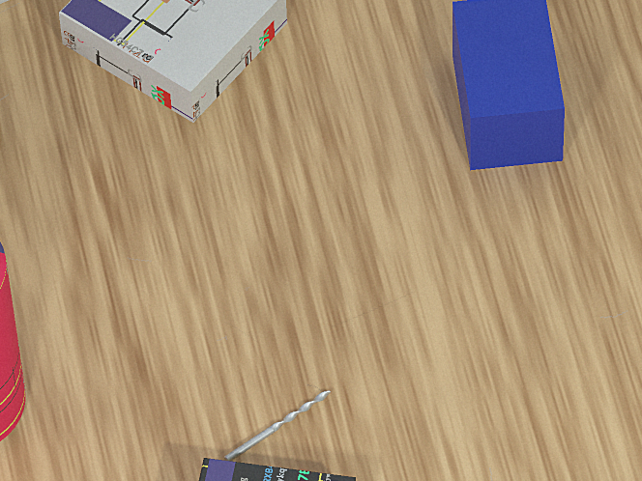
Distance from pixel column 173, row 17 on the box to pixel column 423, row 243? 18 cm
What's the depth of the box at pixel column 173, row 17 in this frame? 224 cm
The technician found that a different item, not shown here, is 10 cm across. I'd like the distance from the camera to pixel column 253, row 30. 224 cm
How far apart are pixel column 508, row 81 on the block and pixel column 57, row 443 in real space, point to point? 29 cm
